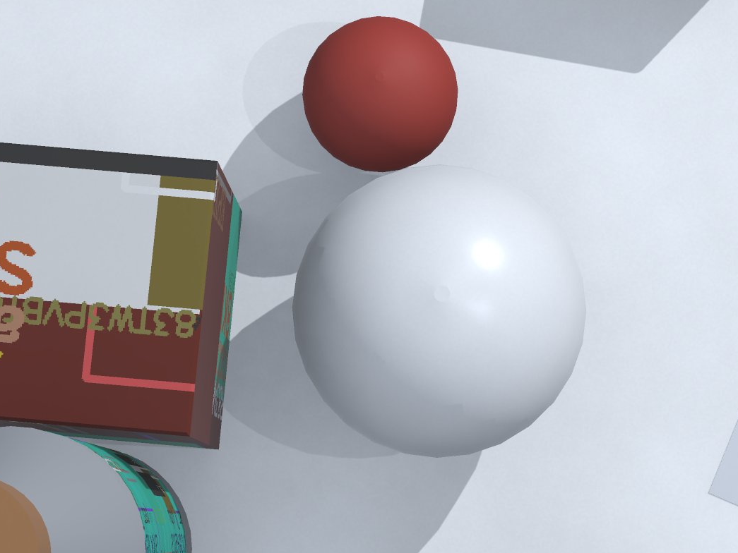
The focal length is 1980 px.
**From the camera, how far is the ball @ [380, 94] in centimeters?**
48.7cm

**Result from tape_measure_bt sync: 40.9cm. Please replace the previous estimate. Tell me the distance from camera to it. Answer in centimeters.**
40.9cm

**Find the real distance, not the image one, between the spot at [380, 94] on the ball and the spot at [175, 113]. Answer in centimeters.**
5.7cm

